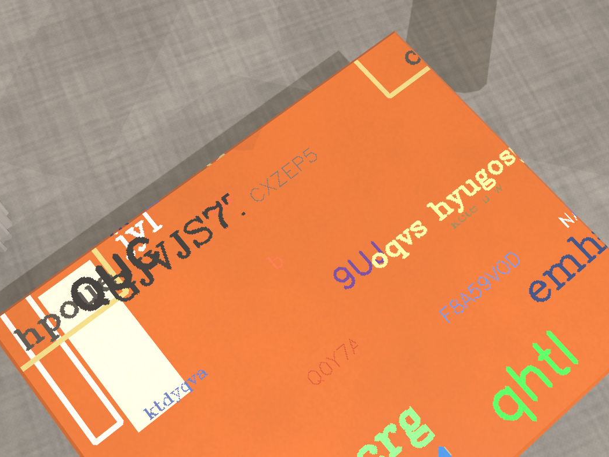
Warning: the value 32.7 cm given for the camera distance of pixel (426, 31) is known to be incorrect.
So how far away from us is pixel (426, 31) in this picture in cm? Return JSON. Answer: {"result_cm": 25.9}
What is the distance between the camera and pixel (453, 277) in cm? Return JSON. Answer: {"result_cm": 19.1}
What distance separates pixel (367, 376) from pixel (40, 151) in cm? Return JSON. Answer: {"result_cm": 12}
